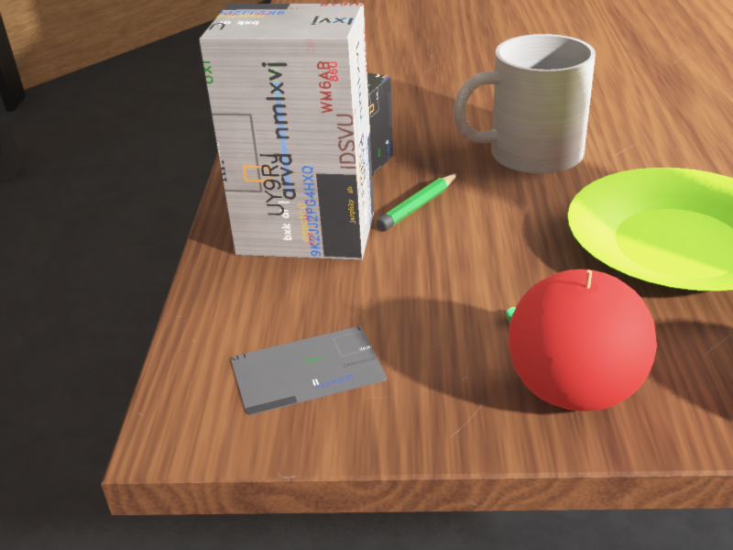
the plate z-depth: 623 millimeters
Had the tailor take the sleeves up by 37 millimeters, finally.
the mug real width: 106 millimeters
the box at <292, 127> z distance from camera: 557 millimeters
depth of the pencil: 656 millimeters
